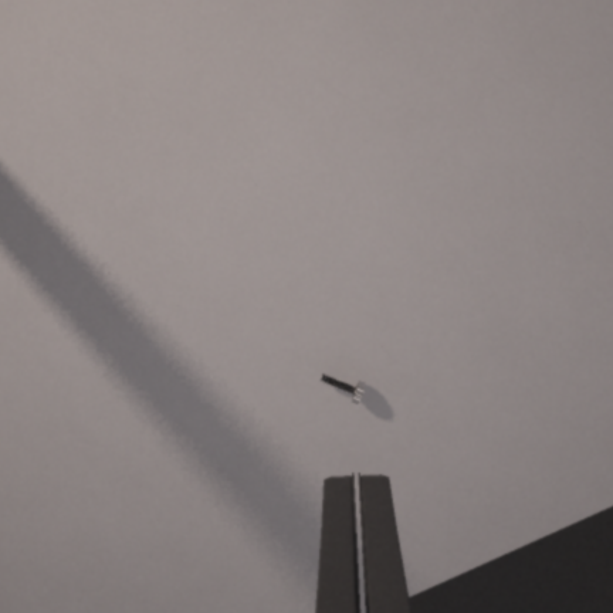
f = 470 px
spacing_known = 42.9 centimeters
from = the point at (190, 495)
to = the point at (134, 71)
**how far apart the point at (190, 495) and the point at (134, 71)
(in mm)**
429mm, going by the figure you gave.

